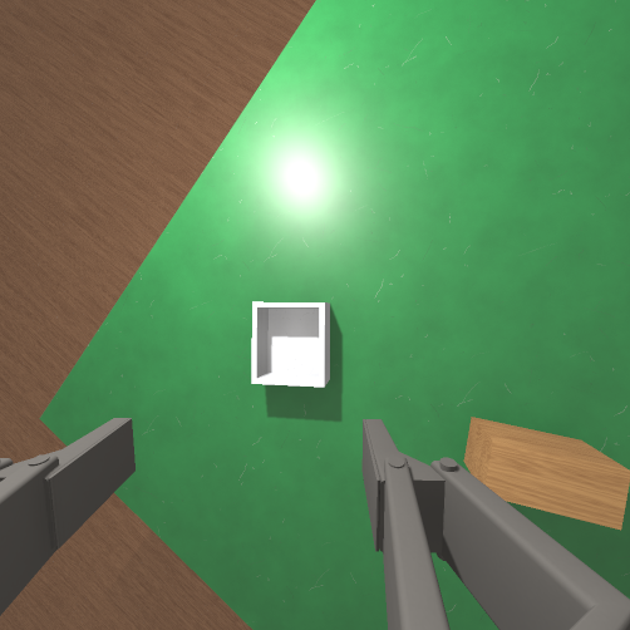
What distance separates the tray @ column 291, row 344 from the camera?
Approx. 384 mm.
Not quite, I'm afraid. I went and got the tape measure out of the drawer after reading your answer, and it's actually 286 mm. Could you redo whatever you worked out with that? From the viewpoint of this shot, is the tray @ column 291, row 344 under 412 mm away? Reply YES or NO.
YES.
